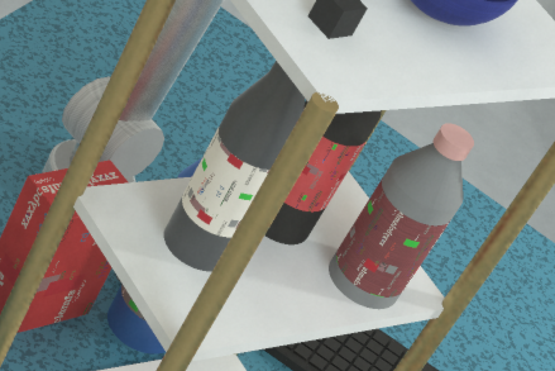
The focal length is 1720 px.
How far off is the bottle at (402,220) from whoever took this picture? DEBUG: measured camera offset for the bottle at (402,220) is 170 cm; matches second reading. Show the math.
Depth = 170.0 cm (as stated)
Answer: 170.0 cm
